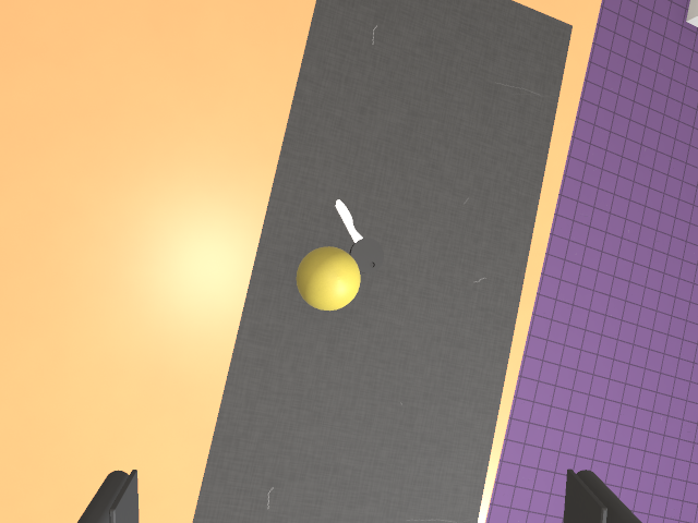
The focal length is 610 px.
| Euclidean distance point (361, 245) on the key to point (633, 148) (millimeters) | 1417 |
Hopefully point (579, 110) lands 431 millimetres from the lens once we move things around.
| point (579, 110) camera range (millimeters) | 1564 |
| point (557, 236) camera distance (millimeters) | 1530 |
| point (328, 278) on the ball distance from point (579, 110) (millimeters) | 1378 |
